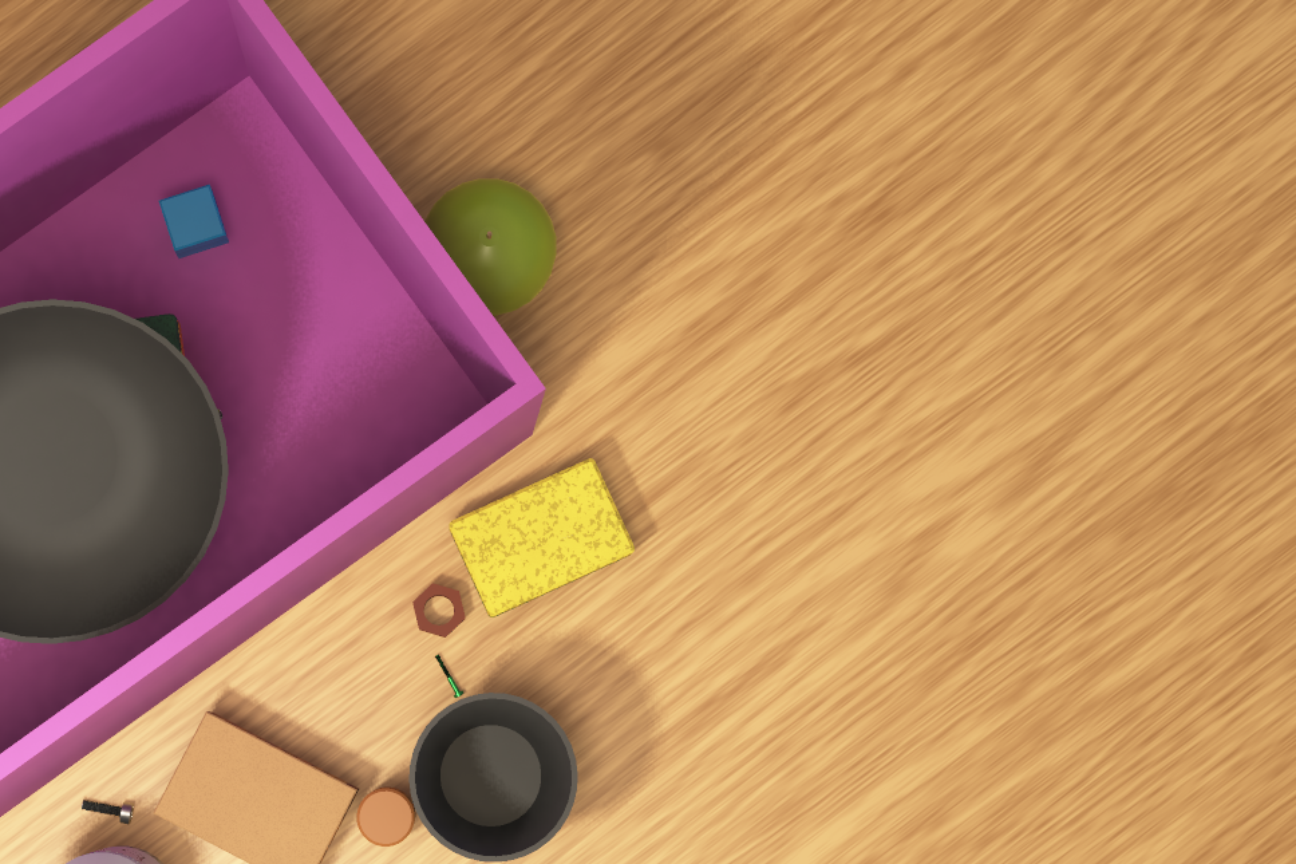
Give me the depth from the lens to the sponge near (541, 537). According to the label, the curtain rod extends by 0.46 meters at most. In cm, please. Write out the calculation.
Physical size ≈ 8.5 cm
Opposite edges: (469, 570), (614, 504)
Size in pixels = √((614 − 469)² + (570 − 504)²) = 159 px
Focal length ≈ 3110 px
Depth = focal length × physical size ÷ size in pixels = 3110 × 8.5 ÷ 159 = 166.3 cm
